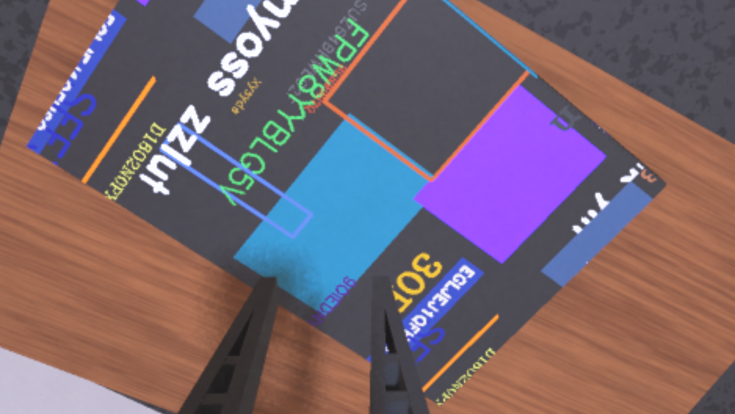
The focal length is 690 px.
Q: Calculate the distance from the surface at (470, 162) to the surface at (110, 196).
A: around 167 mm
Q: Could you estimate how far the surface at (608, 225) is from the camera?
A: around 328 mm
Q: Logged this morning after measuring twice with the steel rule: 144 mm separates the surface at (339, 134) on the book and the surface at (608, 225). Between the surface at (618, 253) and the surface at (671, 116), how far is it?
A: around 78 mm
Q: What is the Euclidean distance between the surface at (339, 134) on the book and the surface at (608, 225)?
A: 144 mm
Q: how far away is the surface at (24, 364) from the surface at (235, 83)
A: around 647 mm
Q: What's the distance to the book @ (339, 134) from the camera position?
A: around 329 mm
